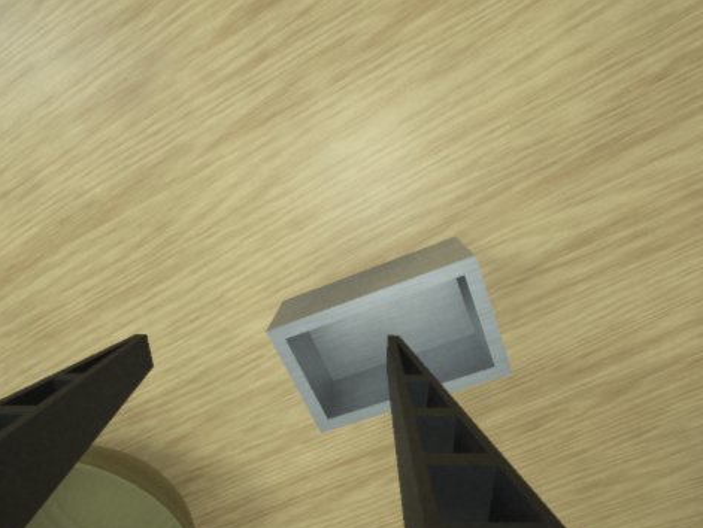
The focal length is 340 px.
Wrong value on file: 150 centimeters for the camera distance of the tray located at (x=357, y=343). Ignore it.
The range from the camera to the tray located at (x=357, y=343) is 18.5 centimeters.
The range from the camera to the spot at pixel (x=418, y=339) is 18.3 centimeters.
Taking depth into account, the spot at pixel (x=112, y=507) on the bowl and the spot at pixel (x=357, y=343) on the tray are 20.6 centimeters apart.
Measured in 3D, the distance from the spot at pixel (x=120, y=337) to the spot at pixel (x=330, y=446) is 13.9 centimeters.
